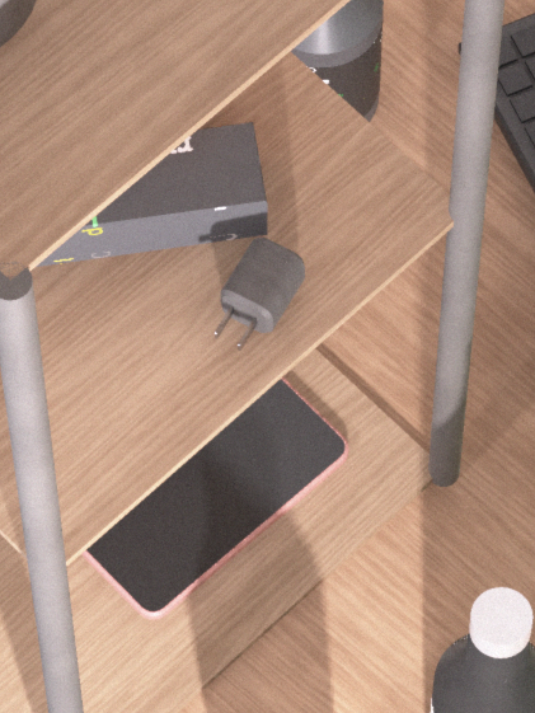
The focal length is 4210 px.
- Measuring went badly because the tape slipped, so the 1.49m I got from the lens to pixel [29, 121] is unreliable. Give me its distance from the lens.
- Roughly 1.7m
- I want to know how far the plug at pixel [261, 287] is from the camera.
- Roughly 1.99m
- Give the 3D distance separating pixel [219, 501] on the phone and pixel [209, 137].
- Roughly 0.34m
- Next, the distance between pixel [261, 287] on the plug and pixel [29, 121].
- Roughly 0.3m
